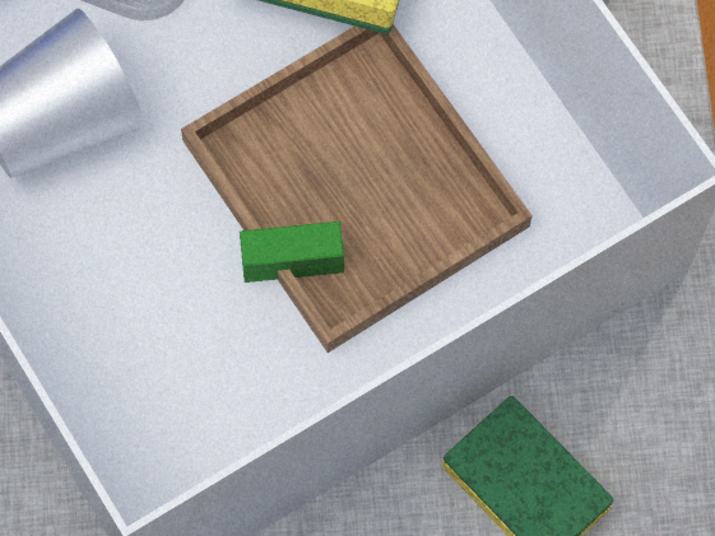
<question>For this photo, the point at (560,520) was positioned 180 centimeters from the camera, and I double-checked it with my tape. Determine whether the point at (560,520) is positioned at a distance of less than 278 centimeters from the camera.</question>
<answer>yep</answer>
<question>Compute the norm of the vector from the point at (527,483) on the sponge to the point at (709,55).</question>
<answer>I get 124 centimeters.</answer>
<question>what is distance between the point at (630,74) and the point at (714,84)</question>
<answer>119 centimeters</answer>
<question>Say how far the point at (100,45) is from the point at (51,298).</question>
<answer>I get 20 centimeters.</answer>
